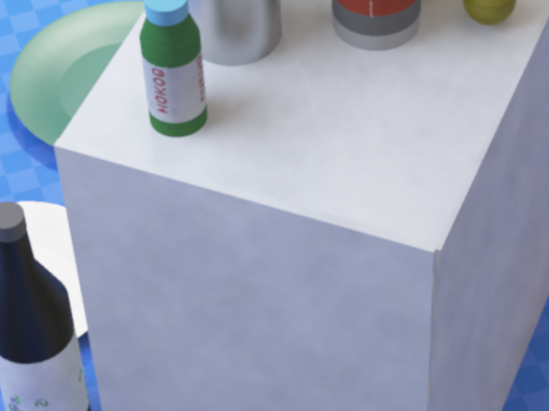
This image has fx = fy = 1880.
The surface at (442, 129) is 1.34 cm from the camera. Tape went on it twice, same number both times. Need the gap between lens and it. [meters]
It looks closer to 1.34 m, so I'd double-check that 1.34 cm.
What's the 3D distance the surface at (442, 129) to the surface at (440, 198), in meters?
0.07 m.
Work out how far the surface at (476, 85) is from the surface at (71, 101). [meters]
0.75 m.
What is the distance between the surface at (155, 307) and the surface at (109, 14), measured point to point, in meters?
0.73 m.
